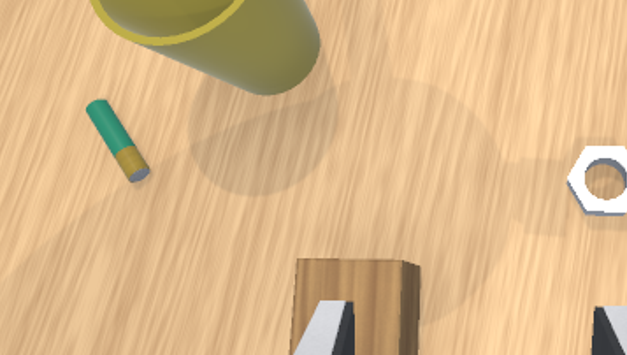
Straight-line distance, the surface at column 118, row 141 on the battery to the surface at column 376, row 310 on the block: 15.3 centimetres.
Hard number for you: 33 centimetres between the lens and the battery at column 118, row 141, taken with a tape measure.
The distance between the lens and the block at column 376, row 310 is 24.6 centimetres.
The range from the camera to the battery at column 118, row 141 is 33 centimetres.
